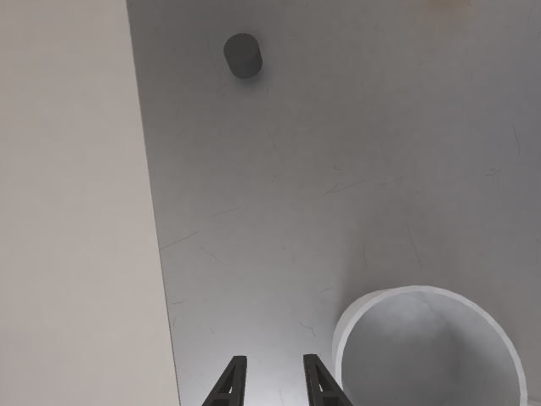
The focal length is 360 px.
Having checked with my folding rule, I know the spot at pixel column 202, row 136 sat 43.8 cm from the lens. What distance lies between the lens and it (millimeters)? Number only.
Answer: 438
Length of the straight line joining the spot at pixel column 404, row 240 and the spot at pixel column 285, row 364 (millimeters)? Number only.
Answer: 174
